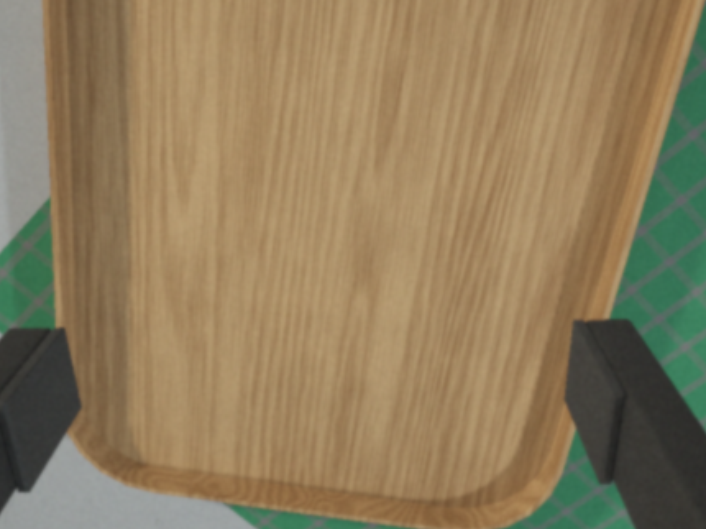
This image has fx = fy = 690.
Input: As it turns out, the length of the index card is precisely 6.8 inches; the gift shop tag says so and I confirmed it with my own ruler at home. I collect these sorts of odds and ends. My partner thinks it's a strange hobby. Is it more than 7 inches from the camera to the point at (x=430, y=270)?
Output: yes
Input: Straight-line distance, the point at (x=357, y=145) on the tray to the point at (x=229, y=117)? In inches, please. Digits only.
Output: 1.7
